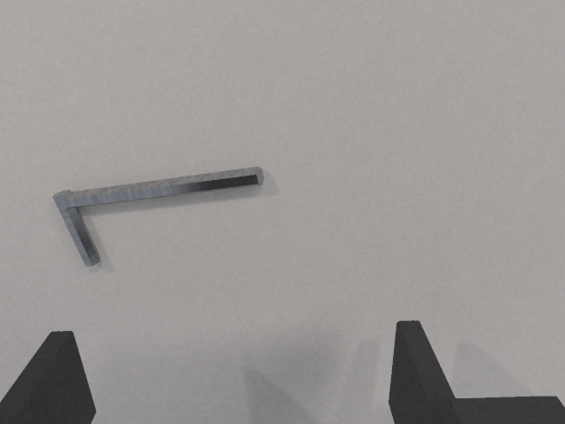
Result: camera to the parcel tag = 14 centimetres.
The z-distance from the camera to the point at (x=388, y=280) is 9.6 centimetres.
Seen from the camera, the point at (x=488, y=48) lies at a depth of 7.1 centimetres.
